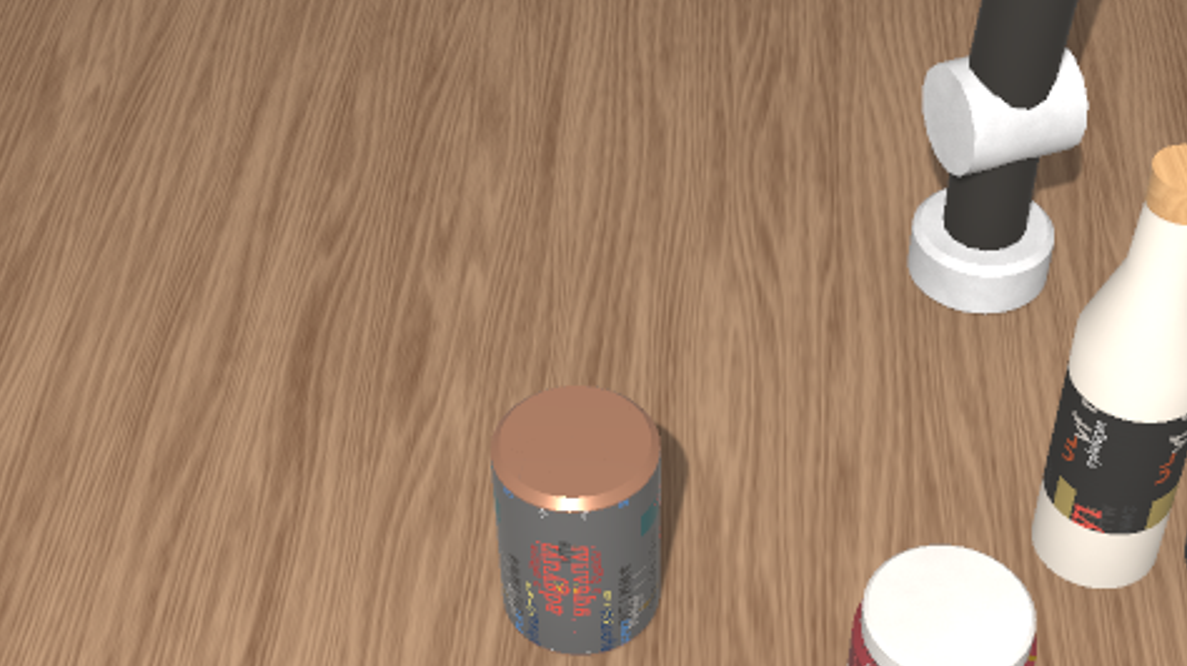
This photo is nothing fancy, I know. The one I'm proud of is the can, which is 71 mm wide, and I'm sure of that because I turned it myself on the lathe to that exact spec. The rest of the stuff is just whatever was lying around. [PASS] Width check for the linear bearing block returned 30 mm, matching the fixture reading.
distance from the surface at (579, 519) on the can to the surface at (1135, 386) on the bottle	241 mm
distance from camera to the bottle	807 mm
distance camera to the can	806 mm
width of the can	71 mm
